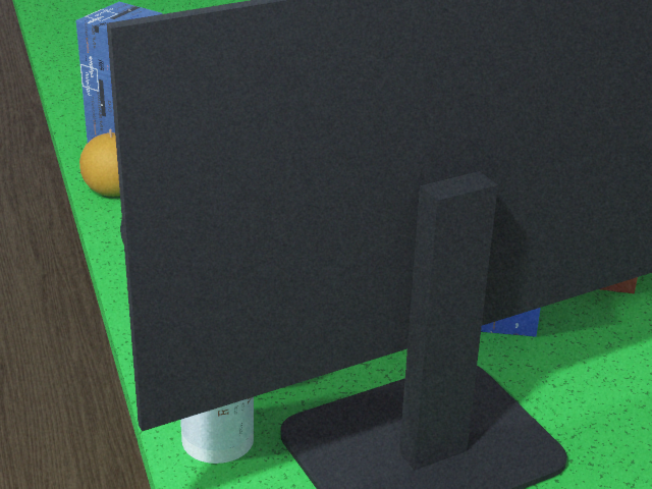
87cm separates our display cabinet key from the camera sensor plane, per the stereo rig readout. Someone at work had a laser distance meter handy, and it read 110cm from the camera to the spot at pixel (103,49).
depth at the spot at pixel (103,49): 110cm
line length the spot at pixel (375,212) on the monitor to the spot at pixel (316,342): 9.2cm
